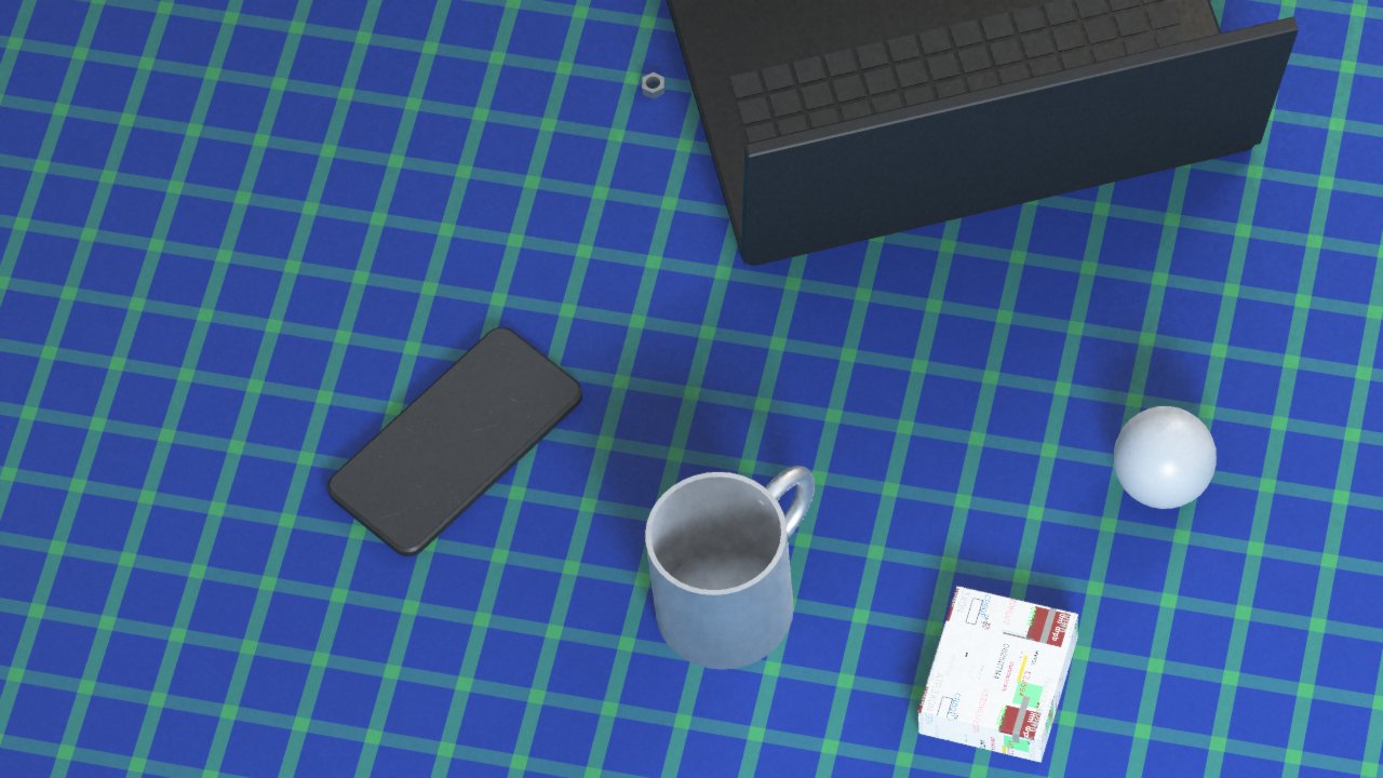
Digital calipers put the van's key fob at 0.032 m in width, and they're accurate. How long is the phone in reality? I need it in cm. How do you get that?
Depth ≈ 289.5 cm
Endpoints: (363, 525), (544, 357)
Span in the image = √((544 − 363)² + (525 − 357)²) = 247 px
Focal length ≈ 5130 px
Physical span = depth × span in the image / focal length = 289.5 × 247 / 5130 = 13.9 cm
